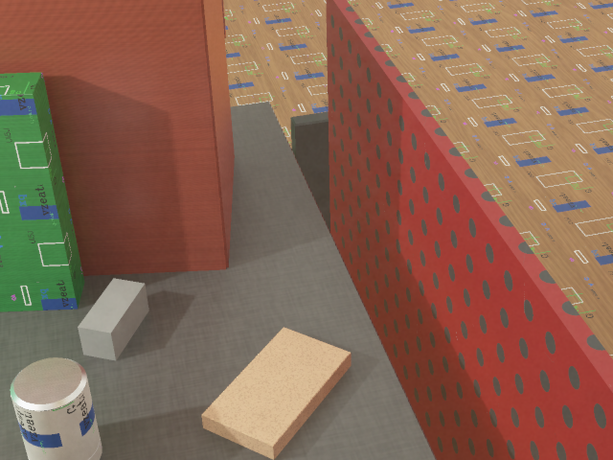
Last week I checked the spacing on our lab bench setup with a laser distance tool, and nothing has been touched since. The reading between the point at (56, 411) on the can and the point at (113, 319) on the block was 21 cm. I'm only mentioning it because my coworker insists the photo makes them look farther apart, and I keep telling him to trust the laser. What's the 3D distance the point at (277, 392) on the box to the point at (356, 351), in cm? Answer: 12.4 cm
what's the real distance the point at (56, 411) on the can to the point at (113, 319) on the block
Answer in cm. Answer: 21 cm
